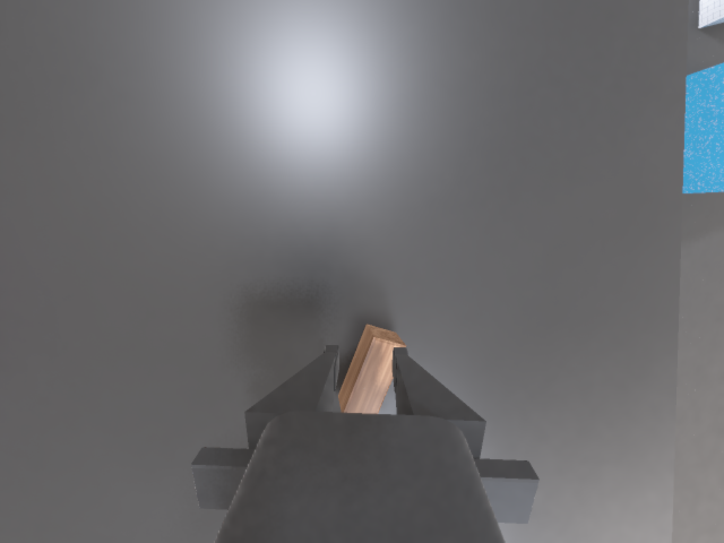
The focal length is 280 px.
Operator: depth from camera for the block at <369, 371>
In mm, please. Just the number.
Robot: 168
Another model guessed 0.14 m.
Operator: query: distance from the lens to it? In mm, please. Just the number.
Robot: 168
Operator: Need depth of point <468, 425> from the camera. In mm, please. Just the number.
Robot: 72
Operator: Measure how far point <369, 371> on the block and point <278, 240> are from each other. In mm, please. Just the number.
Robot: 95
